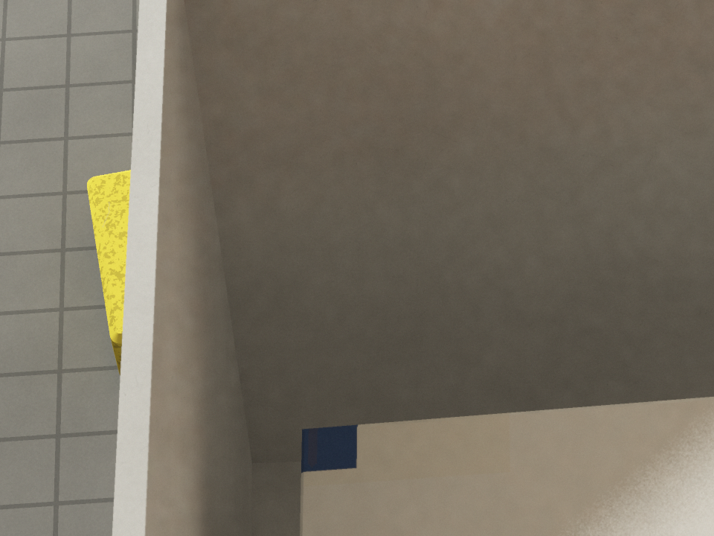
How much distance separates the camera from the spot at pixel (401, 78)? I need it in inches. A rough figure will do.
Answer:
16 inches.
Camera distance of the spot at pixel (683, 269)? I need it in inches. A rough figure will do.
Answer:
18 inches.
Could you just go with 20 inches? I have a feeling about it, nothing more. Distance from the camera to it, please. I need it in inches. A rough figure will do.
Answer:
18 inches.
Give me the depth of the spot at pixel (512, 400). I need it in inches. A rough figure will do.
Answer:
20 inches.
